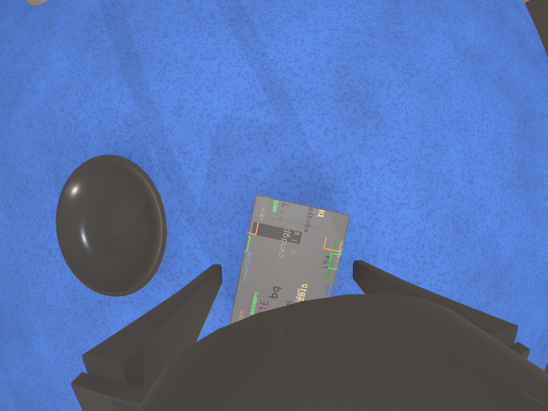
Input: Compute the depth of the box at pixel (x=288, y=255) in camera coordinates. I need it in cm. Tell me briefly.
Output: 14.5 cm or so.
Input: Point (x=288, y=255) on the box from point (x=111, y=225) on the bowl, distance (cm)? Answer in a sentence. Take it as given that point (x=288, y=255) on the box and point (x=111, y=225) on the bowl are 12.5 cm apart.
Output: It comes to 12.5 cm.
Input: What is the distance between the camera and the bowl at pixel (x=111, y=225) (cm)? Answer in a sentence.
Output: It's 16.5 cm away.
